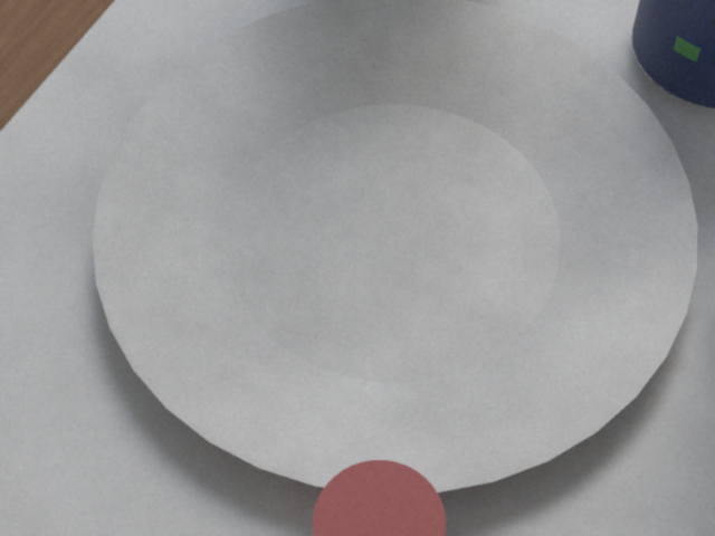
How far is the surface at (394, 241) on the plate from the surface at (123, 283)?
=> roughly 0.094 metres
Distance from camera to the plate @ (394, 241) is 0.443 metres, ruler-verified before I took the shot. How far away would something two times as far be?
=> 0.886 metres
